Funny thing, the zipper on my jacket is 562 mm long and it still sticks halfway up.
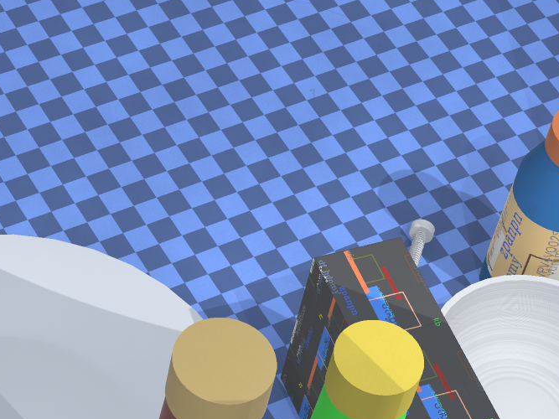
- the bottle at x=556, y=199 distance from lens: 972 mm
